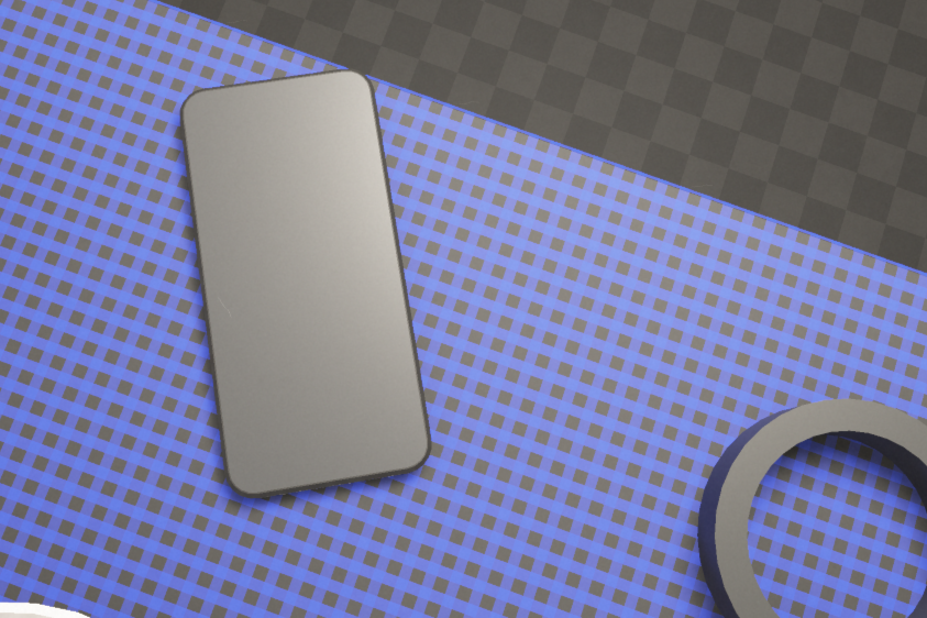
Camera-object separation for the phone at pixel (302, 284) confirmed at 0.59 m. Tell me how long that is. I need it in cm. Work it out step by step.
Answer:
Depth ≈ 59.0 cm (your figure)
Opposite edges: (267, 79), (332, 485)
Apparent span = sqrt((332 - 267)^2 + (485 - 79)^2) = 411 px
Focal length ≈ 1240 px
True span = depth * apparent span / focal length = 59.0 * 411 / 1240 = 19.6 cm
